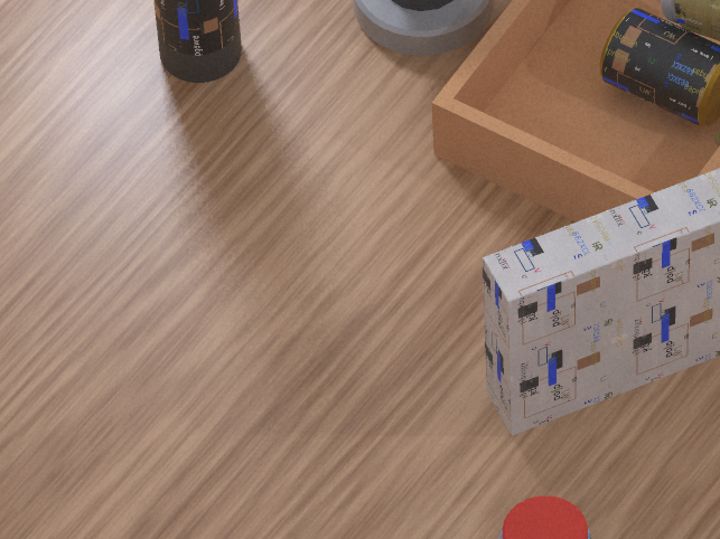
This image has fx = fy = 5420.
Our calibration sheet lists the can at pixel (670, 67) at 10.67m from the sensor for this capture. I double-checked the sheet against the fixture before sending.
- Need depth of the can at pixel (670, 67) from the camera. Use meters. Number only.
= 10.67
